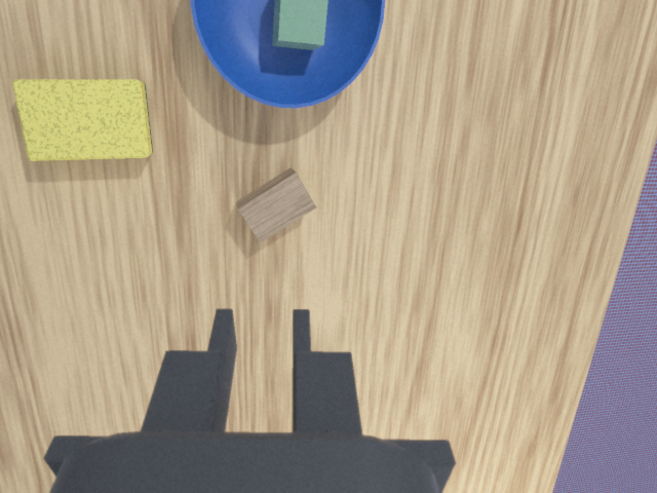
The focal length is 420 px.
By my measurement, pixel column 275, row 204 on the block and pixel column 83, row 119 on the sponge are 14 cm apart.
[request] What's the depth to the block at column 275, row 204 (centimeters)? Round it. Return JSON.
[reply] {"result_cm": 31}
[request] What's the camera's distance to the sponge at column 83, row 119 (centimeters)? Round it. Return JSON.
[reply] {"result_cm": 26}
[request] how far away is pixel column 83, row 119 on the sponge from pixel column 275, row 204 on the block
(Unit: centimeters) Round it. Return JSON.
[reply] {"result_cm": 14}
